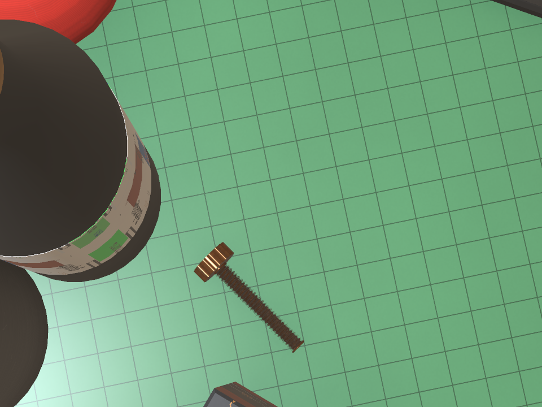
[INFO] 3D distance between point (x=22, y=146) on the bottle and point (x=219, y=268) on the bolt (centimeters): 17.3
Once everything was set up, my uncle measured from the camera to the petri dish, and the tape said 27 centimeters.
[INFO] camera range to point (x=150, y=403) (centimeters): 49.8
